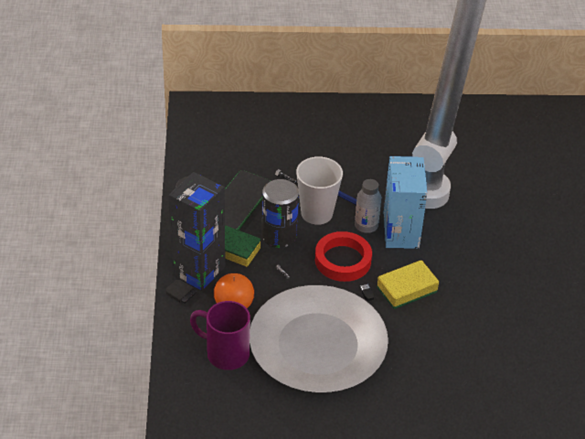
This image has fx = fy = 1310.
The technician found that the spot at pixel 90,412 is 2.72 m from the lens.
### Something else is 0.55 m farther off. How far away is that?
3.27 m

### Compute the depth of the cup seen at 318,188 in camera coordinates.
2.04 m

